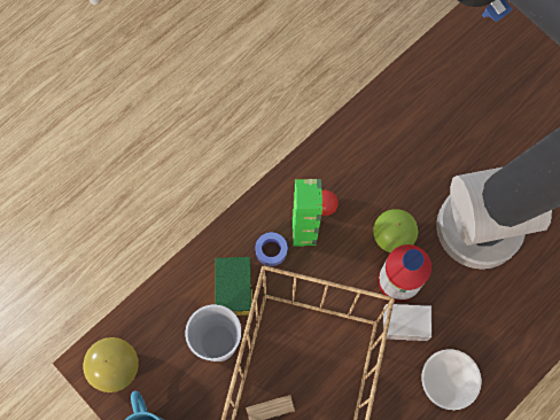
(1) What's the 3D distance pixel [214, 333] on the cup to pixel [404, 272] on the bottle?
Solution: Just about 12.6 in.
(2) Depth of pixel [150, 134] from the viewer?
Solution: It's about 89 in away.
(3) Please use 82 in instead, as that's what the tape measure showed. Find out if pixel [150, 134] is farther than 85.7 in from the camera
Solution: no
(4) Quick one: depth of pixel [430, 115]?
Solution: The depth is 50.2 in.
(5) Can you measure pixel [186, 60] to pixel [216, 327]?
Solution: 45.8 in
